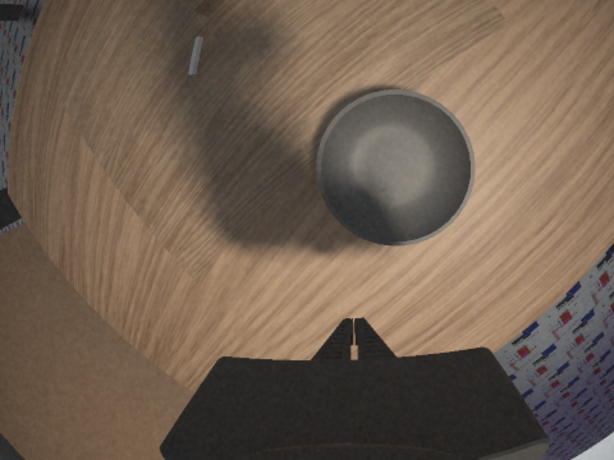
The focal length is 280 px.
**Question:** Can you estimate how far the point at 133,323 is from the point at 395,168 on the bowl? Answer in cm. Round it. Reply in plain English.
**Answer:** Looks like 38 cm.

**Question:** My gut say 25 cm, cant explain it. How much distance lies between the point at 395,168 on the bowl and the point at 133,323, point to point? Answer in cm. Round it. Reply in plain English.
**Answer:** It's about 38 cm.

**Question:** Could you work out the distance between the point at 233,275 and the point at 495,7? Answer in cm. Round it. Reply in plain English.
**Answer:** About 30 cm, straight-line.

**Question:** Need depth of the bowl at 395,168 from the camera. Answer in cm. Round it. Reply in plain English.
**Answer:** I'd say 18 cm.

